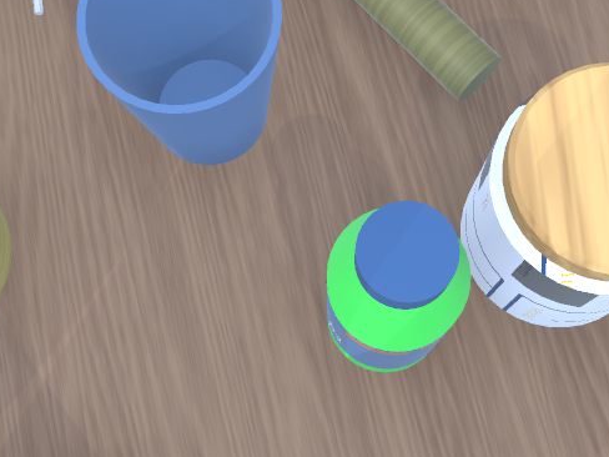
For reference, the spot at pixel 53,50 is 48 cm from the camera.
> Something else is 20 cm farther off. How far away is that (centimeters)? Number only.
68
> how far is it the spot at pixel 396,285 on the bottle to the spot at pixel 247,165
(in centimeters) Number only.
16.6
